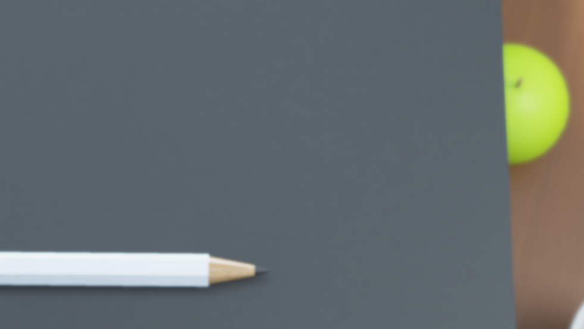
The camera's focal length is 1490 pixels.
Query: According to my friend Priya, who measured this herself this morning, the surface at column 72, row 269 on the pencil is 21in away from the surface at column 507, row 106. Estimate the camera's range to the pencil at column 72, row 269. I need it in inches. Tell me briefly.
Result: That's 18.2in.
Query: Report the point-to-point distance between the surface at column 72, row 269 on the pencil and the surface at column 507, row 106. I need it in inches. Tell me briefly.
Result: 21in, going by the figure you gave.
